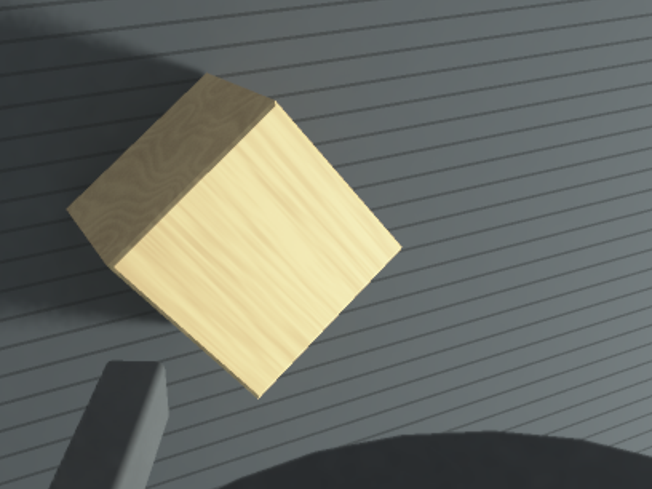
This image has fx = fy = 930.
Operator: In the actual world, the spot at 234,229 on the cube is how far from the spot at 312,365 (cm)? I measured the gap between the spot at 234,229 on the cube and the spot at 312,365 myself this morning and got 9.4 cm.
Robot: 9.4 cm
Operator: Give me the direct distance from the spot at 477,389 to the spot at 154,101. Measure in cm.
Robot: about 15.5 cm
